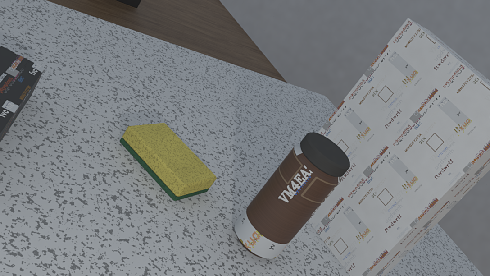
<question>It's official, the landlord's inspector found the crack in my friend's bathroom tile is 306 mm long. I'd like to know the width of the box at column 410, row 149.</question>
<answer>190 mm</answer>
